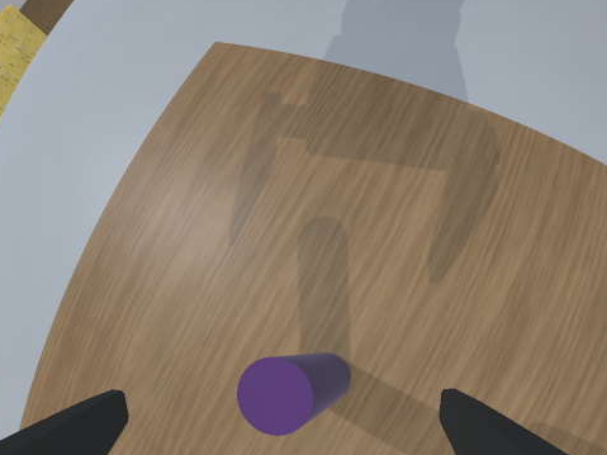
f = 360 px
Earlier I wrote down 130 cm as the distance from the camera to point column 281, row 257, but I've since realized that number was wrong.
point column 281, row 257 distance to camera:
18 cm
